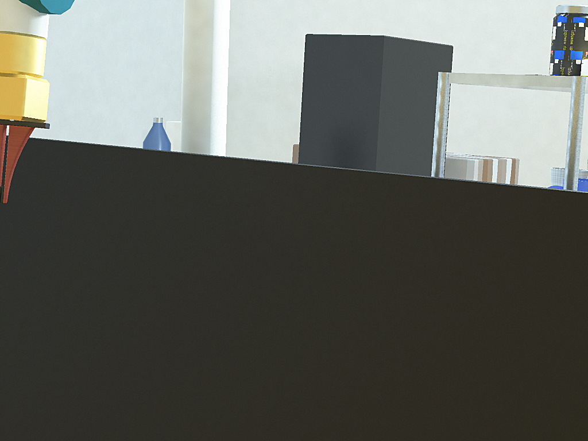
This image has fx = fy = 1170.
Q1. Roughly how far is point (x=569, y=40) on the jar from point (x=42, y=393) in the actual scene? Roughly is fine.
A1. 1 meter.

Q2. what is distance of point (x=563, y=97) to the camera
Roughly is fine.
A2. 5.3 meters.

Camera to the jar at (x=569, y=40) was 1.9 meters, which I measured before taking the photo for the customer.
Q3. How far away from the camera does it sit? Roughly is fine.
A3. 1.9 meters.

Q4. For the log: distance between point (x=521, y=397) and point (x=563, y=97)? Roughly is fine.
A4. 4.2 meters.

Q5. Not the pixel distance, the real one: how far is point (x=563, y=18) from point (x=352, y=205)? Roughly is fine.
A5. 0.7 meters.

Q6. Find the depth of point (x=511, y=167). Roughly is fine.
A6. 4.7 meters.

